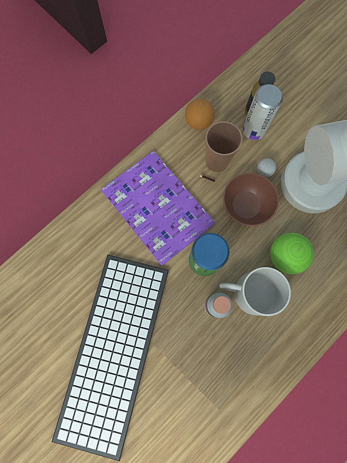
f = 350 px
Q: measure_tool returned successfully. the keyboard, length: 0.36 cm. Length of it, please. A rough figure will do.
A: That 0.36 cm doesn't fit this picture. I'd estimate 0.36 m.
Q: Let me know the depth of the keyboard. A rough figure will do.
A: 0.67 m, roughly.
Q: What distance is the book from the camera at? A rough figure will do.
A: 0.74 m from the camera.
